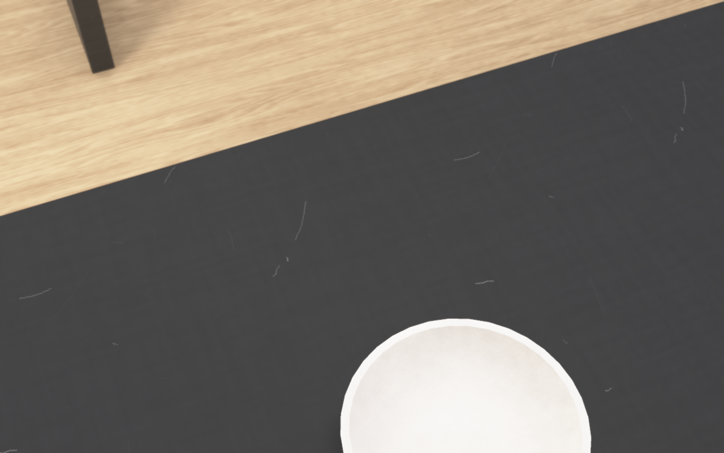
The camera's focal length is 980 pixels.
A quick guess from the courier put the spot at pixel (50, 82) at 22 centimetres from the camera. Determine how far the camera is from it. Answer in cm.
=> About 145.1 centimetres from the camera.
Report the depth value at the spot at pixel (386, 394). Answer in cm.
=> Maybe 36 centimetres.
